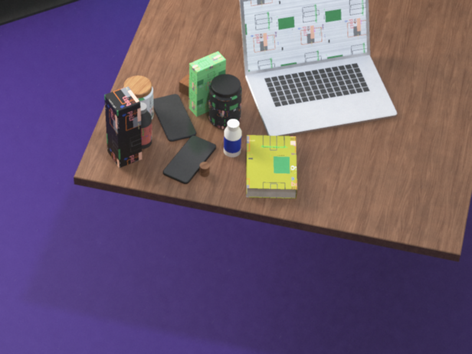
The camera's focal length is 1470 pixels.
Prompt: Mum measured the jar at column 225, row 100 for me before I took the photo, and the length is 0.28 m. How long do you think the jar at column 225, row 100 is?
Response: The stated value is 0.28 m.

